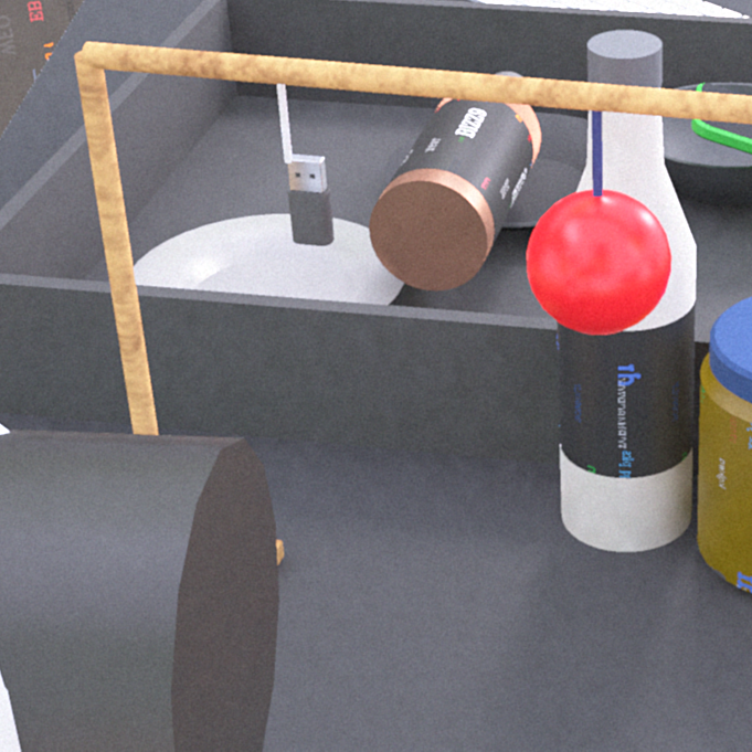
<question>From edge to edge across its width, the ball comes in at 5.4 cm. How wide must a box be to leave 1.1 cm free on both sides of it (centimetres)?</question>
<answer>7.6 cm.</answer>
